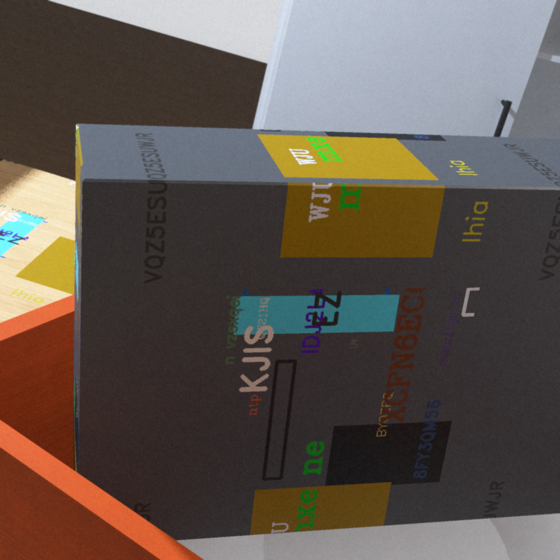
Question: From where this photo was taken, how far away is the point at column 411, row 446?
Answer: 39.5 cm

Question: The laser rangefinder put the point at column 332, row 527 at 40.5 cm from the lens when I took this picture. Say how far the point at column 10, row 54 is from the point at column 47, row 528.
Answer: 392.6 cm

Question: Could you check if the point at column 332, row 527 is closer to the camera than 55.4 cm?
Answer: Yes

